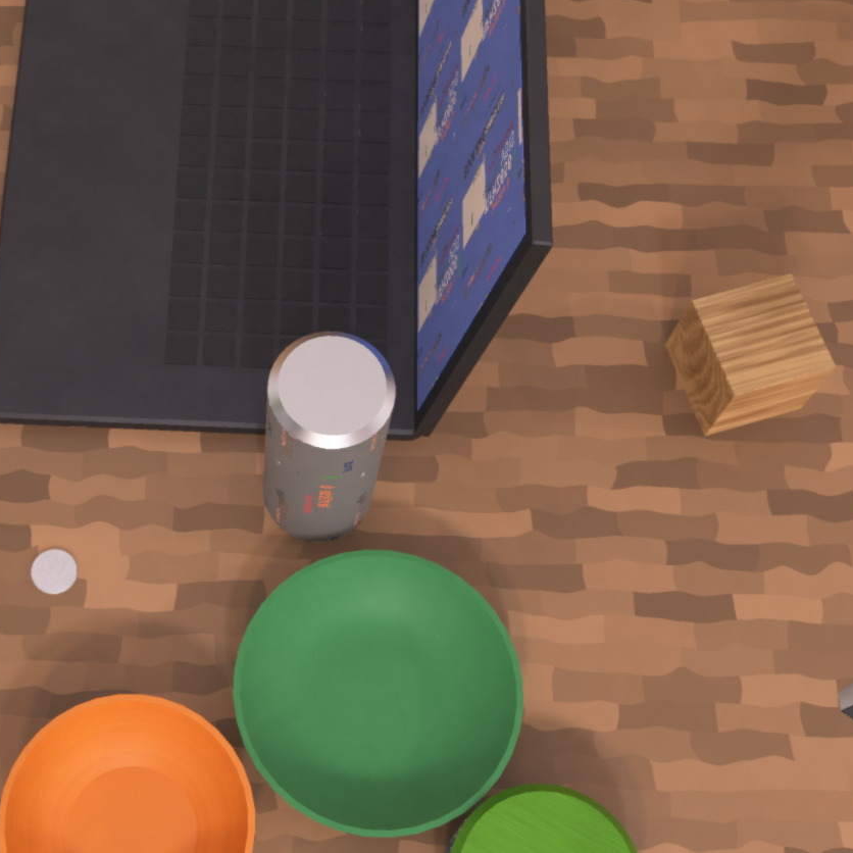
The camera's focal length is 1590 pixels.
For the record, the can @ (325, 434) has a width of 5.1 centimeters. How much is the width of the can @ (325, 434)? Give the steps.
True size ~ 5.1 cm (from the question)
So the width is 5.1 cm.
